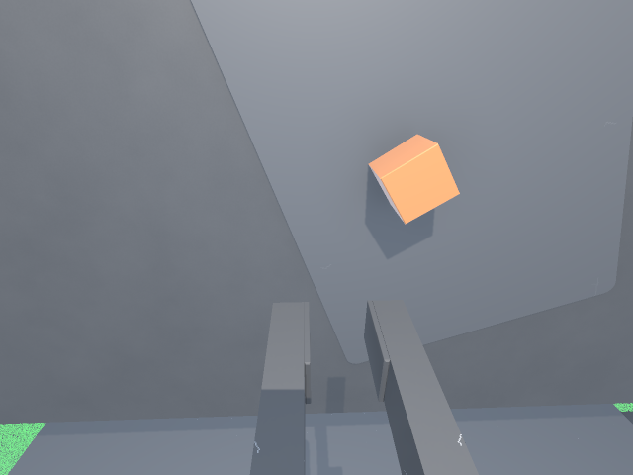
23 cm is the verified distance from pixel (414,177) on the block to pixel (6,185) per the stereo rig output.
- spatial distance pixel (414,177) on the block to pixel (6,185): 23 cm
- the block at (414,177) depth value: 16 cm
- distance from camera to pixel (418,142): 17 cm
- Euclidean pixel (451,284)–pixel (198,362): 20 cm
